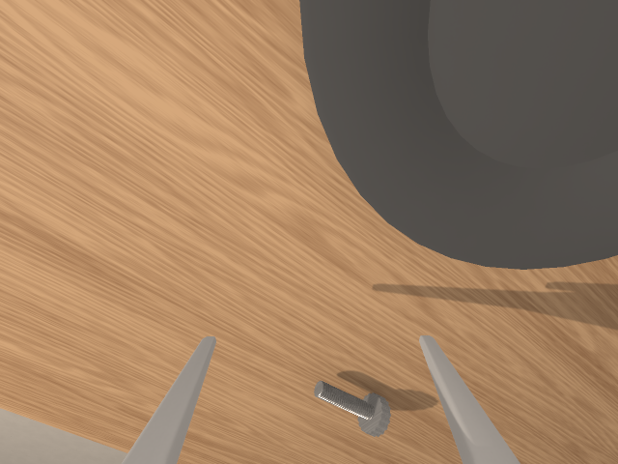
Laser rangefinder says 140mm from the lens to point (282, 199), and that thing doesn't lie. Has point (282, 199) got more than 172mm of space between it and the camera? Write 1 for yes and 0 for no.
0
